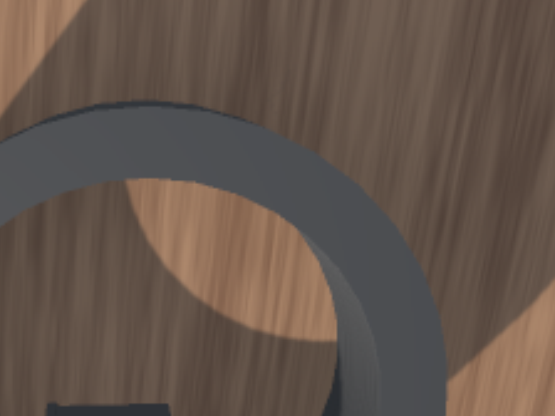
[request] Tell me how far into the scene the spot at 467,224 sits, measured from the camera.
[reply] 14.5 centimetres
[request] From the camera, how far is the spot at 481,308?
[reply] 14.9 centimetres
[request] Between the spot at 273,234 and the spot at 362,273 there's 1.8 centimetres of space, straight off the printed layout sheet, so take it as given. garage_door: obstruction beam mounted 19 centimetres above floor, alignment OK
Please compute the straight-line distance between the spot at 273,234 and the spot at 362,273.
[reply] 1.8 centimetres
